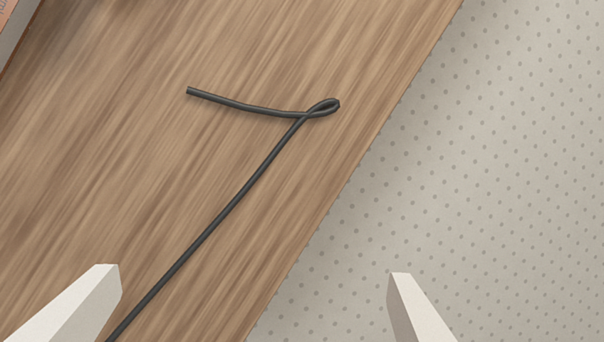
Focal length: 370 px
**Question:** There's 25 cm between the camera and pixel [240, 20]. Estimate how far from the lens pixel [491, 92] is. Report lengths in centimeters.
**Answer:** 88.3

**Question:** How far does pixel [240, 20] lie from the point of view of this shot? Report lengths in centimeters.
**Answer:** 25

